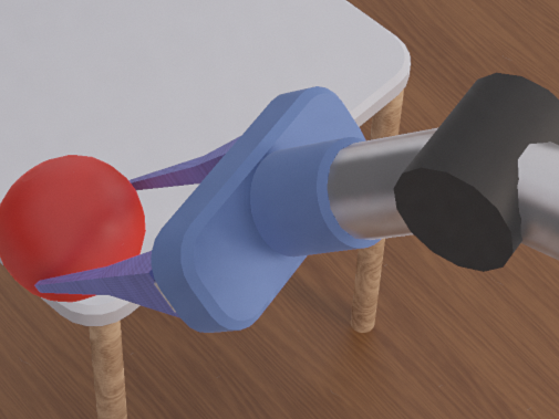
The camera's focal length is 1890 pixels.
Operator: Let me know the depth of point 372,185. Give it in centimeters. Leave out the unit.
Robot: 75.3
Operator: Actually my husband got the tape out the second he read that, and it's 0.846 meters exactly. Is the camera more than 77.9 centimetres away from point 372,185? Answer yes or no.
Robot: yes
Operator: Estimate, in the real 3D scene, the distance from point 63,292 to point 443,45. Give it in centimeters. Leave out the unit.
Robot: 180.2
